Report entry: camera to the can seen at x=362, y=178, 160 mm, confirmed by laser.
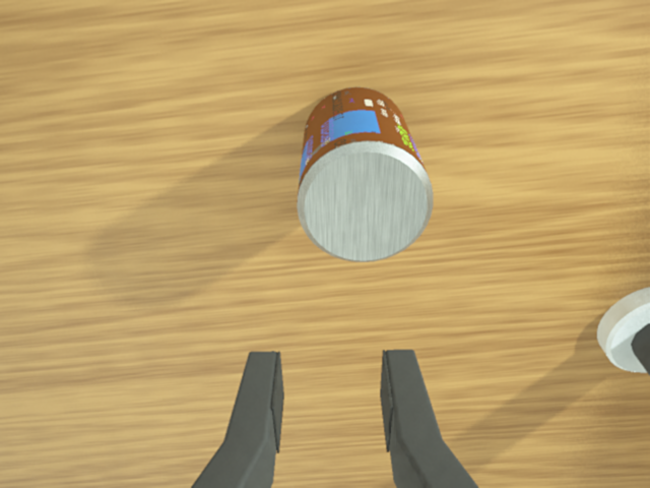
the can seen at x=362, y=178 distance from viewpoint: 160 mm
